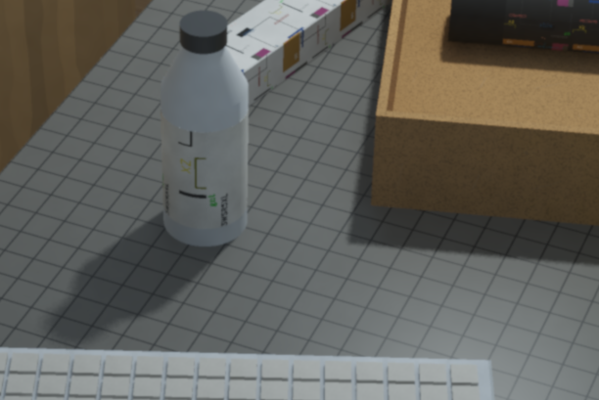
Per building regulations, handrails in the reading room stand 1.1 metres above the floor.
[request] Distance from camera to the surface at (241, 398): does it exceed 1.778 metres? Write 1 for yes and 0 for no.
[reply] 0
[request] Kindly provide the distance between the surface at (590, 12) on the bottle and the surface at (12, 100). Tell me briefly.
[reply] approx 0.641 metres
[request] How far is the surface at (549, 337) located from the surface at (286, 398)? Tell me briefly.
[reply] It comes to 0.183 metres.
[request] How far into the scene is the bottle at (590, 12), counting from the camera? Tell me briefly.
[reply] Looks like 1.468 metres.
